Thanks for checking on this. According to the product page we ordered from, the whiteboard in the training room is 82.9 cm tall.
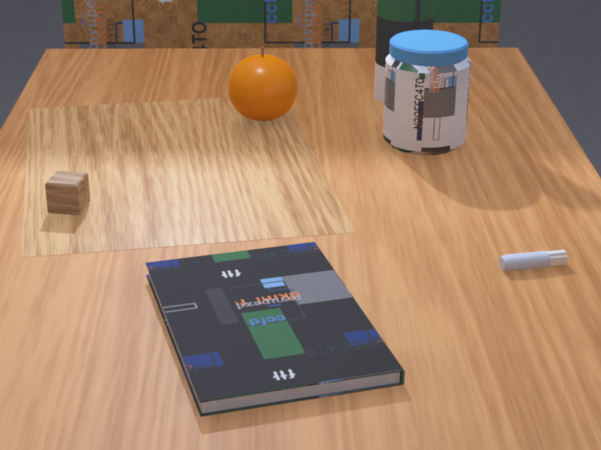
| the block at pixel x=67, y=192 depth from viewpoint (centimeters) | 102.3 |
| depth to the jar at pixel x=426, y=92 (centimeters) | 112.8 |
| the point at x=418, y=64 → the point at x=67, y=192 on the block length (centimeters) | 34.4 |
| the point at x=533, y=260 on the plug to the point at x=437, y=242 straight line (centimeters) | 8.6 |
